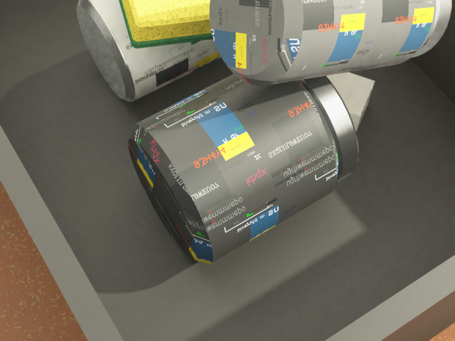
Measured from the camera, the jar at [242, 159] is 35.9 centimetres away.
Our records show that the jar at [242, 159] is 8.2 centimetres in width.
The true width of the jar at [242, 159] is 8.2 centimetres.
